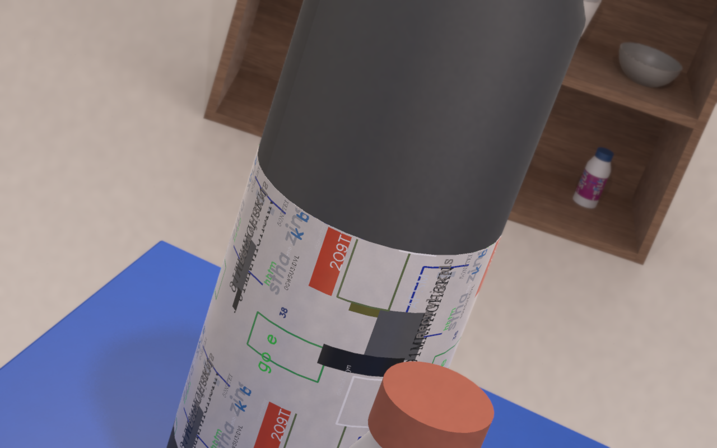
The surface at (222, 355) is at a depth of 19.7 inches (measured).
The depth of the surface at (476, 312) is 84 inches.
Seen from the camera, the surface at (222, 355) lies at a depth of 19.7 inches.
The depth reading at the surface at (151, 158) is 88.3 inches.
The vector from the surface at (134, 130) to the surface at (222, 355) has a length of 72.6 inches.
